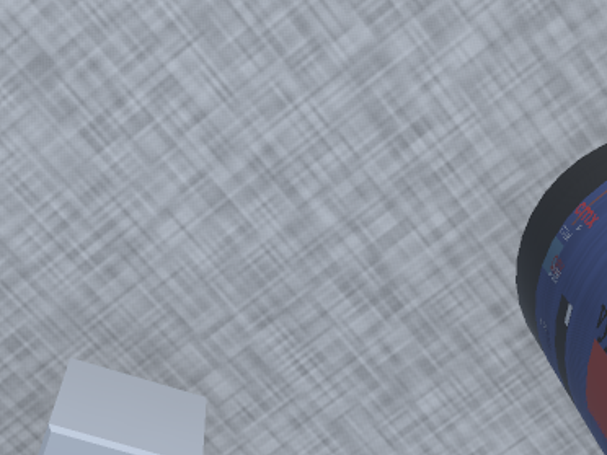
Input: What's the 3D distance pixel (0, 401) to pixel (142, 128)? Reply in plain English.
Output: Going straight from pixel (0, 401) to pixel (142, 128) covers 6cm.
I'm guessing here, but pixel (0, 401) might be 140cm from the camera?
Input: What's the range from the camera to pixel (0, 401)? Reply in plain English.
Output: The distance between the lens and pixel (0, 401) is 20.8cm.
